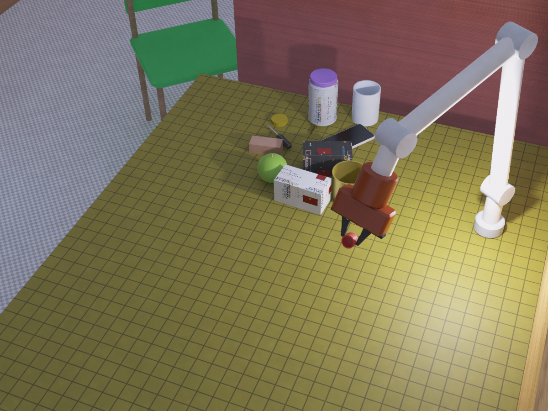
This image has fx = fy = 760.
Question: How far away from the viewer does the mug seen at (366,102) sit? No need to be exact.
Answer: About 210 centimeters.

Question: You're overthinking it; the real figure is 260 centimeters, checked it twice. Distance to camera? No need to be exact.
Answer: 260 centimeters.

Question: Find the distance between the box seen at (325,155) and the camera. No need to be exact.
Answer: About 242 centimeters.

